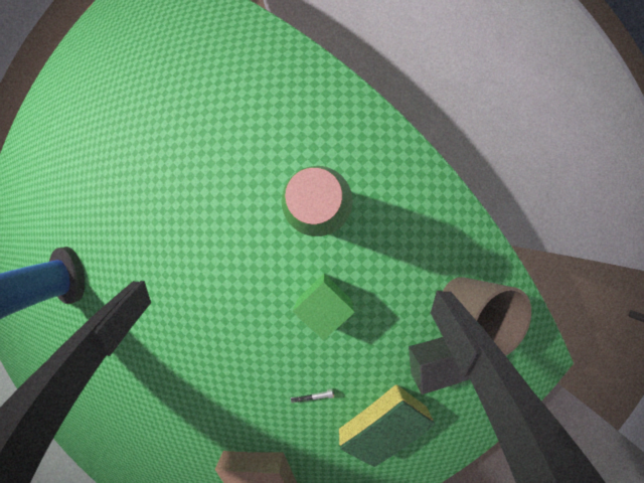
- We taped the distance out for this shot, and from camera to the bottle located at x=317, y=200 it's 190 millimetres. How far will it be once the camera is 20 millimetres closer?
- 170 millimetres
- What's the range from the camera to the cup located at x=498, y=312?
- 315 millimetres
